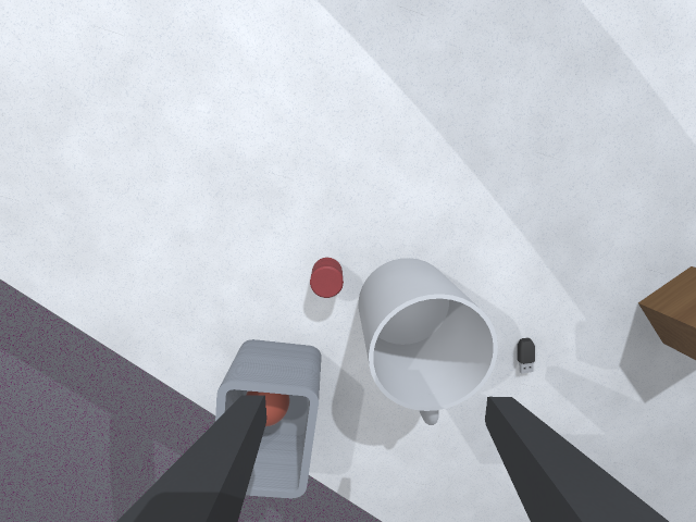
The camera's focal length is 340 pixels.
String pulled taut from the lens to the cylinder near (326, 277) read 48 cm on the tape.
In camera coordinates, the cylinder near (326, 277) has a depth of 48 cm.
